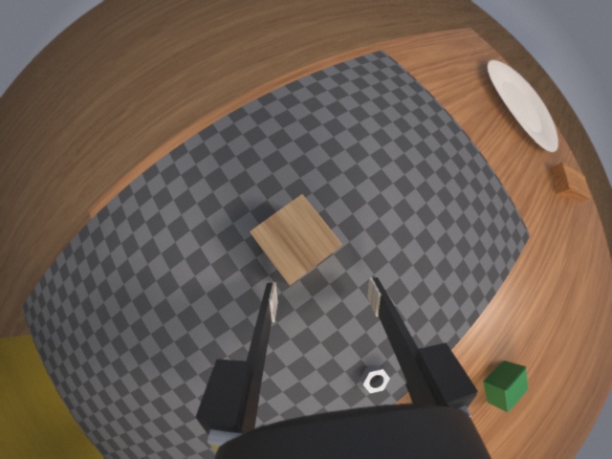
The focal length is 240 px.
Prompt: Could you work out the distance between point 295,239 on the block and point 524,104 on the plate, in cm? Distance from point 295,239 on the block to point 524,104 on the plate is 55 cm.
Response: 55 cm

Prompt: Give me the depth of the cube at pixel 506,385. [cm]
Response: 16.2 cm

